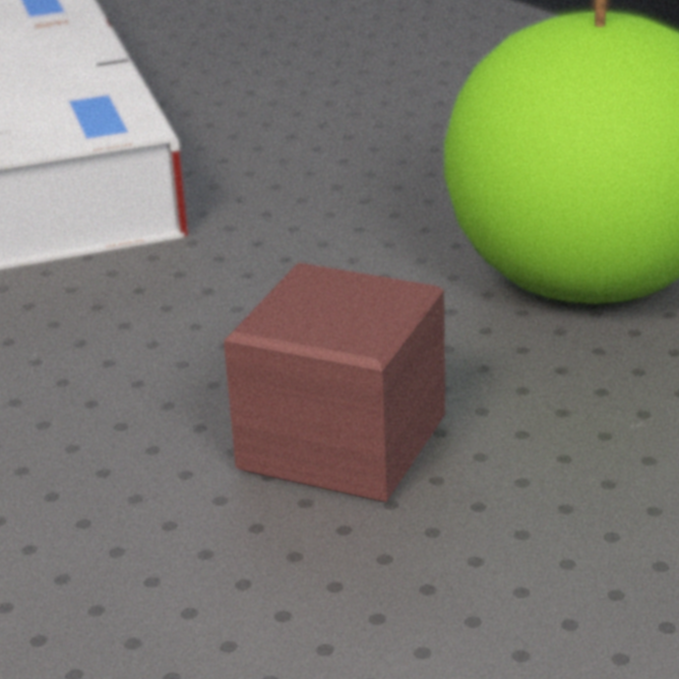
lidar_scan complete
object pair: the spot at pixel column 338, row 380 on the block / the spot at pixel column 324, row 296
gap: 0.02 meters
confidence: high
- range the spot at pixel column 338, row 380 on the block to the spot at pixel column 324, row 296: 0.02 meters
